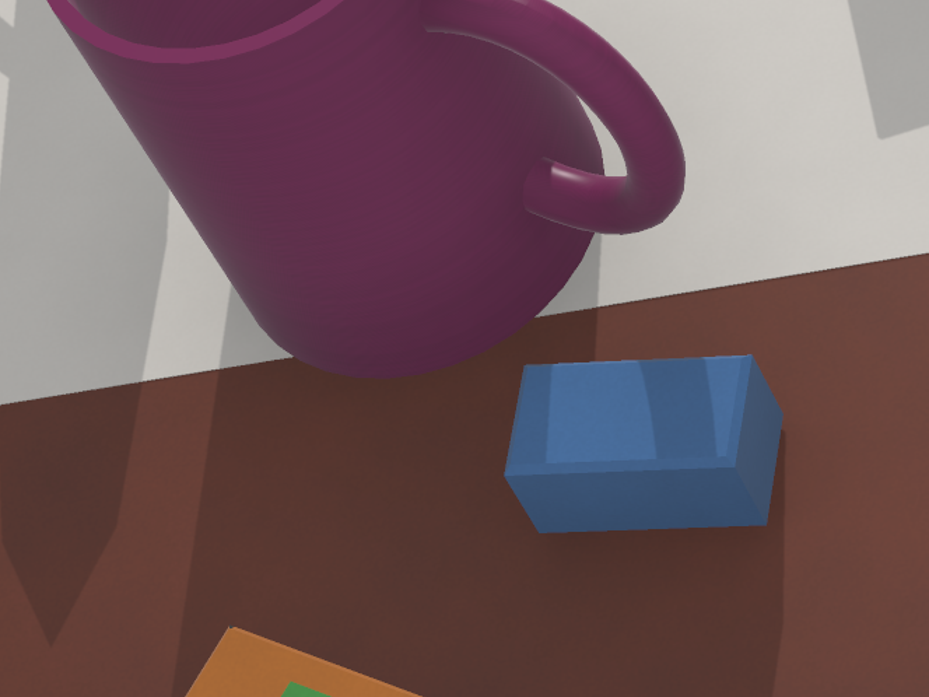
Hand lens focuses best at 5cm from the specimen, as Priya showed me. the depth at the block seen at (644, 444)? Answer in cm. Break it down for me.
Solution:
Real size ≈ 4.5 cm
Opposite edges: (510, 448), (778, 439)
Apparent size = √((778 - 510)² + (448 - 439)²) = 268 px
Focal length ≈ 5350 px
Depth = focal length × real size / apparent size = 5350 × 4.5 / 268 = 89.8 cm
